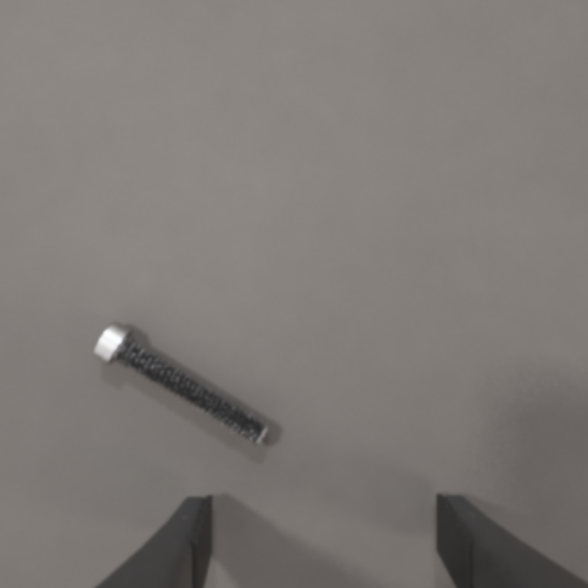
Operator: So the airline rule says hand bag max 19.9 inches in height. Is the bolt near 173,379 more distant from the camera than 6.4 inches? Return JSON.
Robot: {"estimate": false}
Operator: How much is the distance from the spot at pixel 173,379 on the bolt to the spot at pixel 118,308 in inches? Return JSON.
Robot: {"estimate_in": 0.9}
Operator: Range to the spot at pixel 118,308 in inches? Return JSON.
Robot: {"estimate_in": 5.3}
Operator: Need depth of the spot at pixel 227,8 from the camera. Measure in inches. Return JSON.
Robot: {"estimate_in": 5.2}
